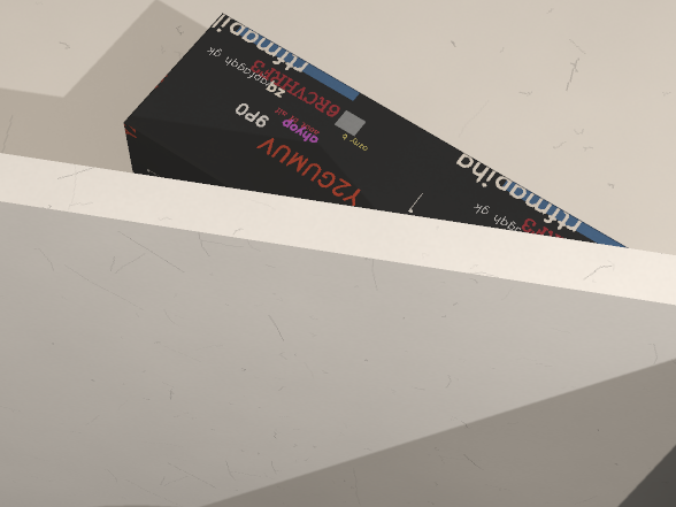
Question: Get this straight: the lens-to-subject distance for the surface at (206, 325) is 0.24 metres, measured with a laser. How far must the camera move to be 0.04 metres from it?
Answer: 0.2 metres

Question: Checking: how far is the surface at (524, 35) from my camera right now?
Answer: 0.409 metres

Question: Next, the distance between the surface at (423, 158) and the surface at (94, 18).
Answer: 0.105 metres

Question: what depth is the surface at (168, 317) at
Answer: 0.24 metres

